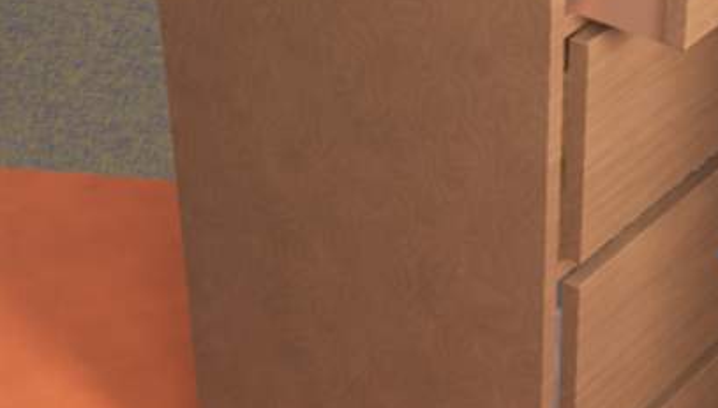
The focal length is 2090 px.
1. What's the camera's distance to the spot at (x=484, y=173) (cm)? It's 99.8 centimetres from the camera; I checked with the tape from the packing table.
99.8 centimetres
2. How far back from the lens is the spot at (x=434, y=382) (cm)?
109.6 centimetres
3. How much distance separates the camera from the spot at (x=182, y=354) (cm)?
141.8 centimetres
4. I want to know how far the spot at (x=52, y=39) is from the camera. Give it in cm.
320.8 centimetres
